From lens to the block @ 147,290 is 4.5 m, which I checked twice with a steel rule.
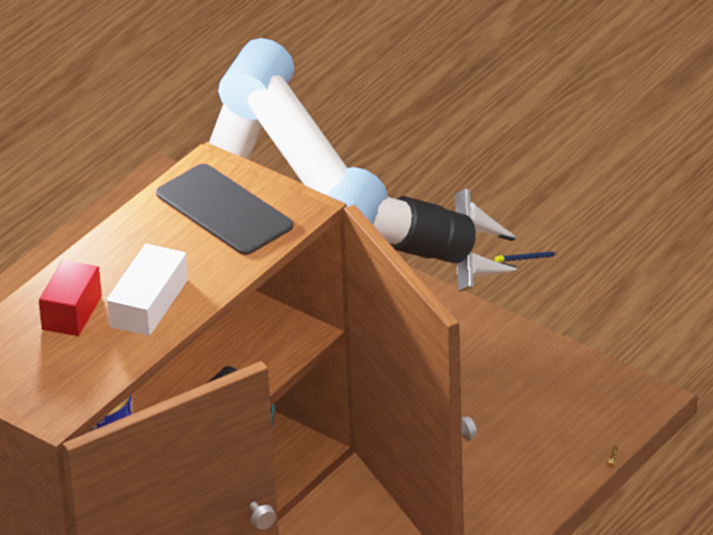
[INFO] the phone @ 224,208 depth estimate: 4.7 m.
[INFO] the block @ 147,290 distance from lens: 4.5 m.
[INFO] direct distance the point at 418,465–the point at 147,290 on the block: 0.5 m.
